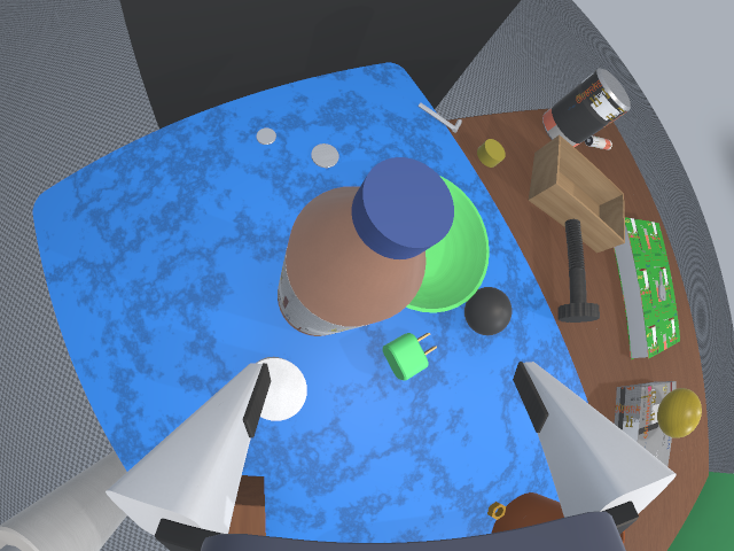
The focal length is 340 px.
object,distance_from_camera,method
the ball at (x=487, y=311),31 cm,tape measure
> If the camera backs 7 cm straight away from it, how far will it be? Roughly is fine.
38 cm
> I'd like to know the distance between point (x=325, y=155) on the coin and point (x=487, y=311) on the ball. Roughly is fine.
23 cm
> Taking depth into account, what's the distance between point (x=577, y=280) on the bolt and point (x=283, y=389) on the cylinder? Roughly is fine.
36 cm
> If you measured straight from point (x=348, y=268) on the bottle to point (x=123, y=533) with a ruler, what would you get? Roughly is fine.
165 cm
